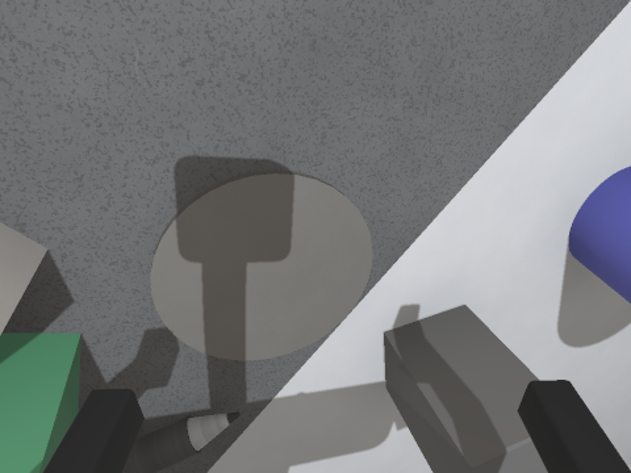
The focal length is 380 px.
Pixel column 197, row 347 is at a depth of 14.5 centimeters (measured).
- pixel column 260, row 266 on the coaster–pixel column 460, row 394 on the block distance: 9.1 centimeters.
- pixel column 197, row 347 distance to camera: 14.5 centimeters.
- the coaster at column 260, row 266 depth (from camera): 13.6 centimeters.
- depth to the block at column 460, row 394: 14.5 centimeters.
